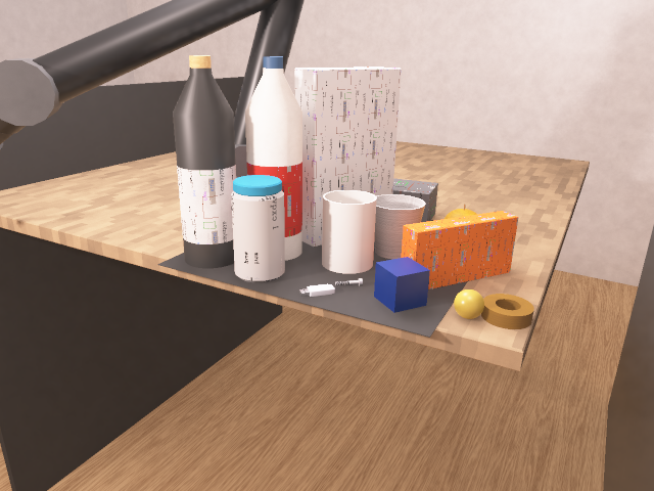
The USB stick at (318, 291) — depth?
Approximately 0.735 m.
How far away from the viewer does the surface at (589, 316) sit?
Approximately 2.535 m.
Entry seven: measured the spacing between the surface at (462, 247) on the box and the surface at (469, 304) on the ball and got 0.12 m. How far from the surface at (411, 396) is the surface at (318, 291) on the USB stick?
Approximately 1.29 m.
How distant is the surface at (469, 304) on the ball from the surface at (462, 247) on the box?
0.12 m.
